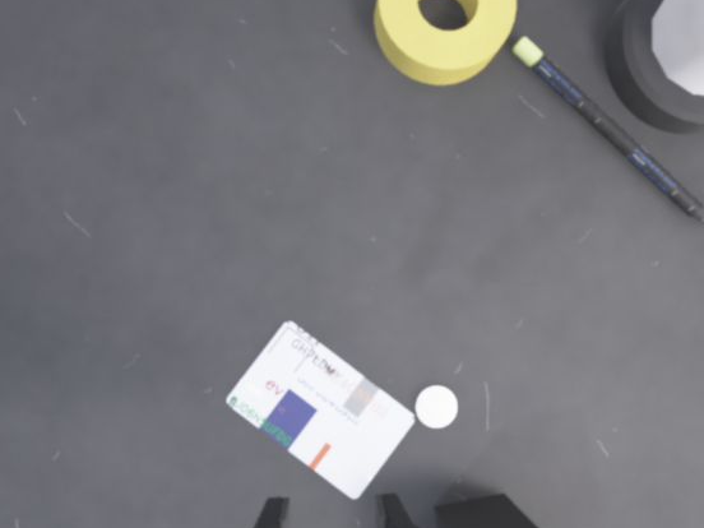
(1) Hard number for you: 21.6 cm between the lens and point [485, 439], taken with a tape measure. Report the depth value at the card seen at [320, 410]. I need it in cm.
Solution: 21.1
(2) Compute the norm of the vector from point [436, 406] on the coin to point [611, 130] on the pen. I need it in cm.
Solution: 14
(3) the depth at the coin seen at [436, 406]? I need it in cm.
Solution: 21.4
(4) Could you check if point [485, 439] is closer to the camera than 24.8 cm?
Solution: yes
